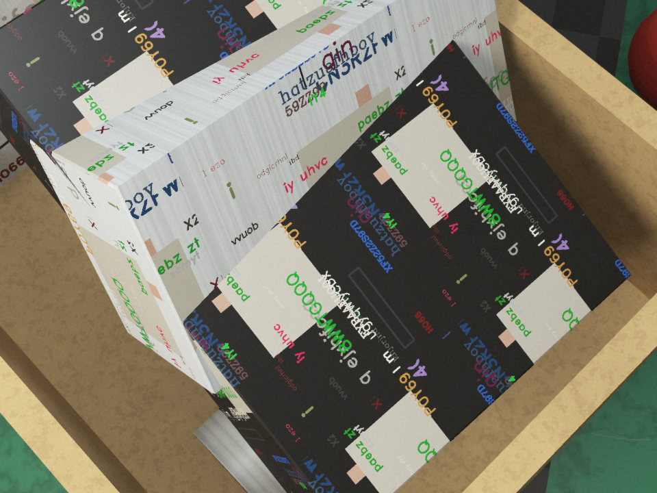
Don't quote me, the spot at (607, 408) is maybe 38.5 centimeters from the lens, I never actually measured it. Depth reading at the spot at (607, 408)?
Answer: 49.4 centimeters
